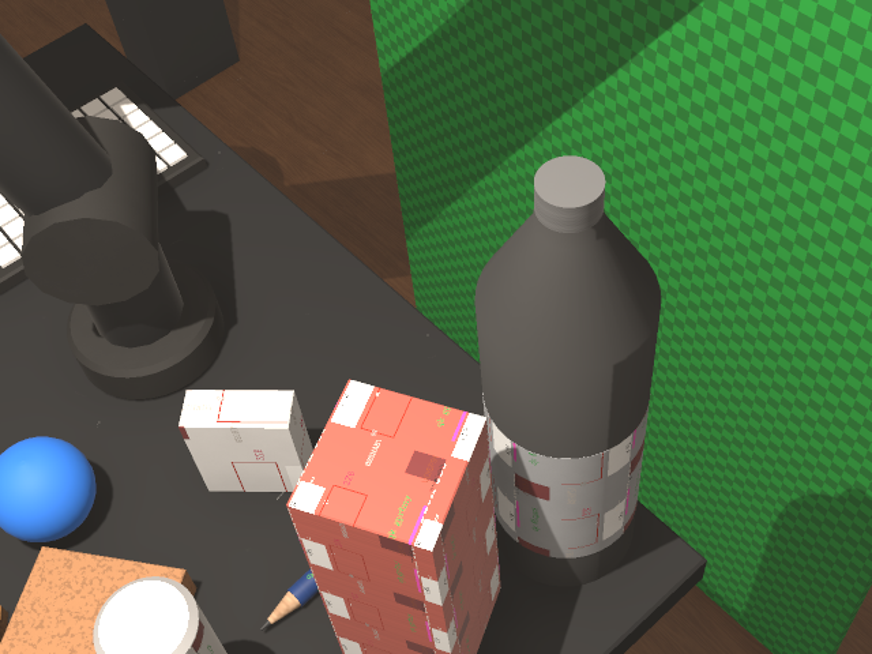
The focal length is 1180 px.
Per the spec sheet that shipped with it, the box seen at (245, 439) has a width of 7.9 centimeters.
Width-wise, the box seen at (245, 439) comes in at 7.9 centimeters.
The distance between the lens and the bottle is 54 centimeters.
